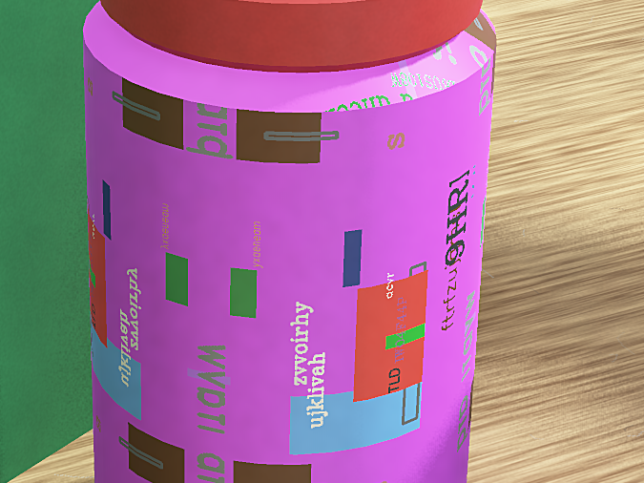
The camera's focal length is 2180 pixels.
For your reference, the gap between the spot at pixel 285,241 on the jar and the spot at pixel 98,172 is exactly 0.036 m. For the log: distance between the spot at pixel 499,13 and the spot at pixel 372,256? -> 0.323 m
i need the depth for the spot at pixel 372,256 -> 0.341 m
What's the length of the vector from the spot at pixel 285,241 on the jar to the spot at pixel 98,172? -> 0.036 m
